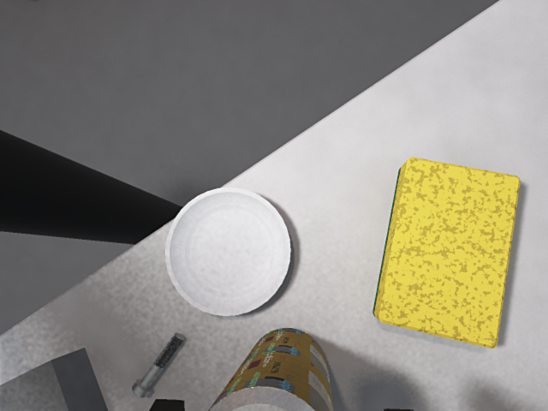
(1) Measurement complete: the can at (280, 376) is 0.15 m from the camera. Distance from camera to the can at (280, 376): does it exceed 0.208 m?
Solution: no
